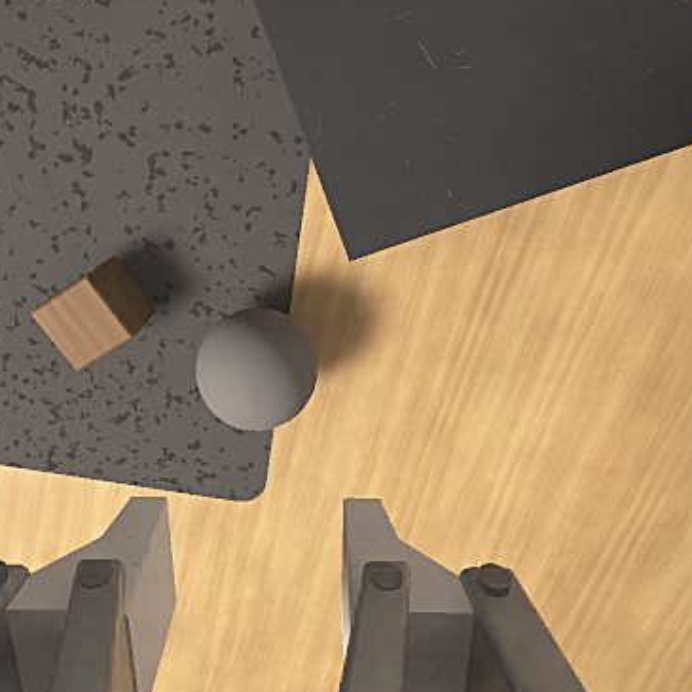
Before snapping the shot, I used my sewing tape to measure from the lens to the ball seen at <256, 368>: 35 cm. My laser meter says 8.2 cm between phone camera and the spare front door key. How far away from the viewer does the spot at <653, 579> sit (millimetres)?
Roughly 507 millimeters

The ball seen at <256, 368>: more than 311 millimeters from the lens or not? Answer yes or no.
Yes

